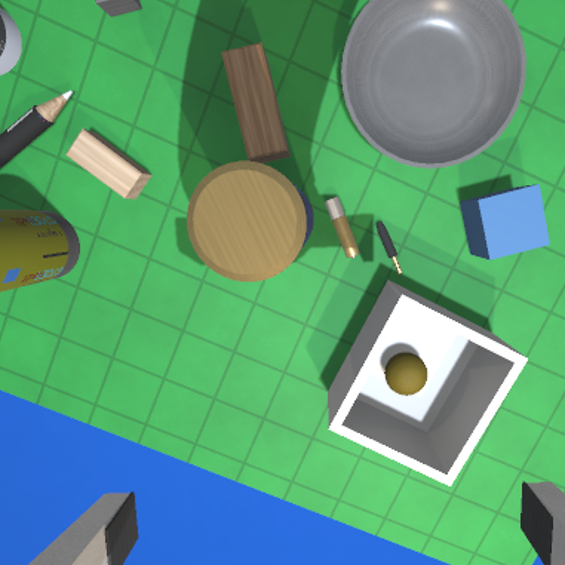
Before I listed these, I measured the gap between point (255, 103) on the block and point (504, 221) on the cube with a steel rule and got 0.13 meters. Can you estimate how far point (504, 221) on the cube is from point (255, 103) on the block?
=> 0.13 meters
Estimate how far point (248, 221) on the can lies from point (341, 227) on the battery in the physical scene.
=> Approximately 0.097 meters
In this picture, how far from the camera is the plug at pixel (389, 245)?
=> Approximately 0.23 meters
